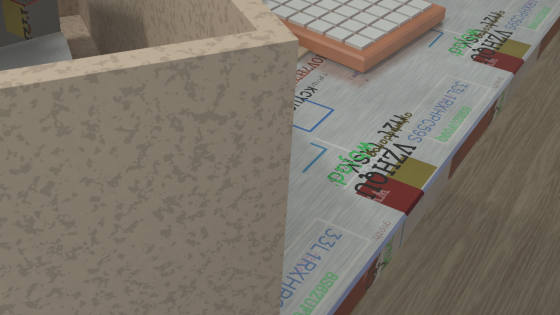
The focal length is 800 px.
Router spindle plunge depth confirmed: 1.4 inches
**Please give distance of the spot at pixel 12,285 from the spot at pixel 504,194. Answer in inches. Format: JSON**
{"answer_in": 62.9}

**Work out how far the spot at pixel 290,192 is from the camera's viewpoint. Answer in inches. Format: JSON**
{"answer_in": 19.9}

